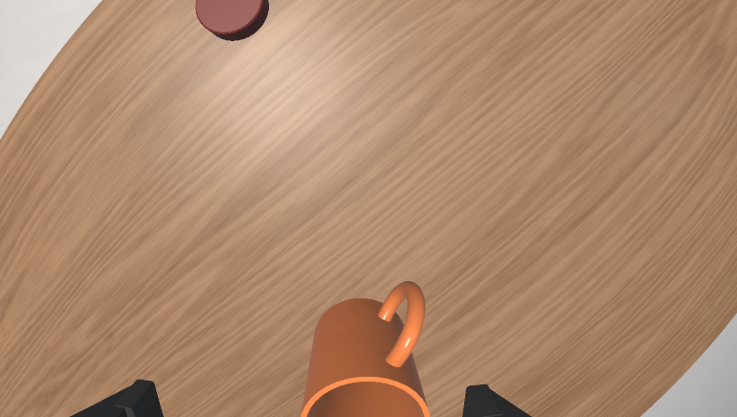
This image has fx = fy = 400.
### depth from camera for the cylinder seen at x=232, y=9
22.6 centimeters.

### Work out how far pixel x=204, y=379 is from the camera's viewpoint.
29.4 centimeters.

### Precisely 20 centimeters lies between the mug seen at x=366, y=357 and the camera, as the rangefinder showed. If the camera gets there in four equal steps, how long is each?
5 centimeters.

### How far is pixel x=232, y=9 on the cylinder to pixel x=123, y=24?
9.5 centimeters.

